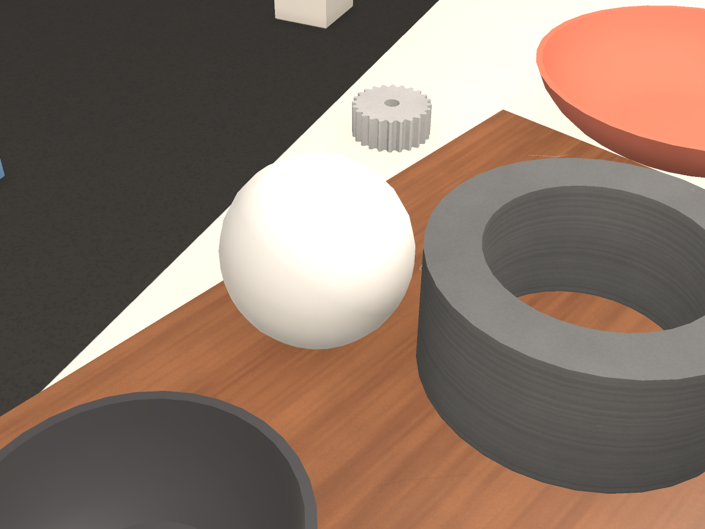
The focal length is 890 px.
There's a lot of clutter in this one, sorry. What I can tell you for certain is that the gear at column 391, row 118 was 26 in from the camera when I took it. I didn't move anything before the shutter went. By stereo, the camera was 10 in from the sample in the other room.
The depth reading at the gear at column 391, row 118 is 26 in.
